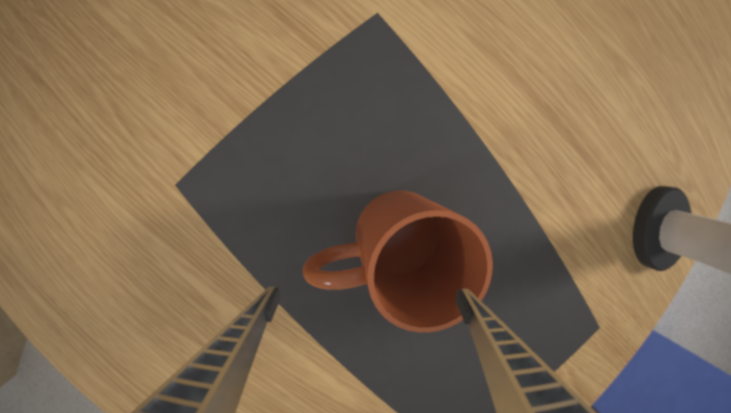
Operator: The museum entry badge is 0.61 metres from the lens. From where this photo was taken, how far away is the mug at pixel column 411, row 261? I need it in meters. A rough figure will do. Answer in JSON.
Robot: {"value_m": 0.28}
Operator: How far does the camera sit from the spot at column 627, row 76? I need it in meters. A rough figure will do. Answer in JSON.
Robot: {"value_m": 0.28}
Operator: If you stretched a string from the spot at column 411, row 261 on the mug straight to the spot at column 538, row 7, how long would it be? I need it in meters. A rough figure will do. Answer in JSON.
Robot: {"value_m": 0.25}
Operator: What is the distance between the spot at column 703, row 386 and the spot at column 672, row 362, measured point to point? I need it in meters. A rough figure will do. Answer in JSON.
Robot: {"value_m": 0.19}
